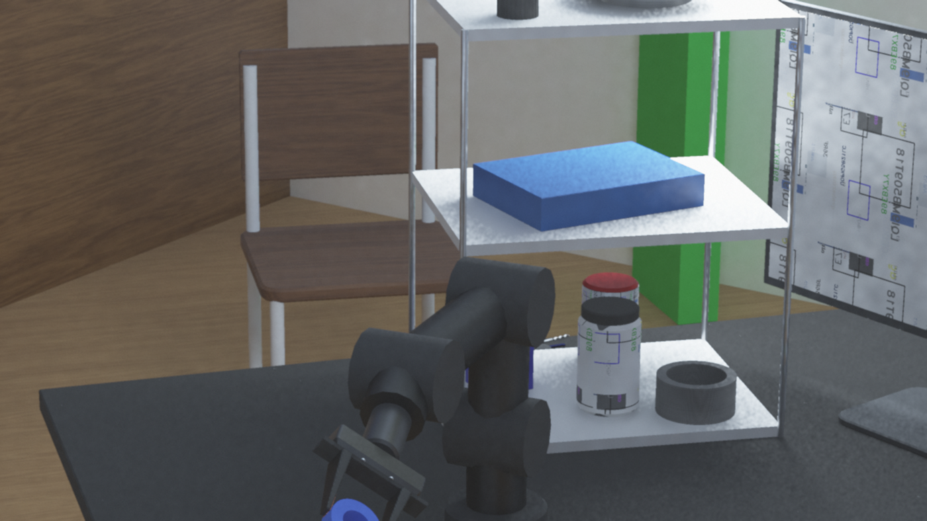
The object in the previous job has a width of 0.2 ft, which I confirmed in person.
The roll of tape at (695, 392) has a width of 0.3 ft.
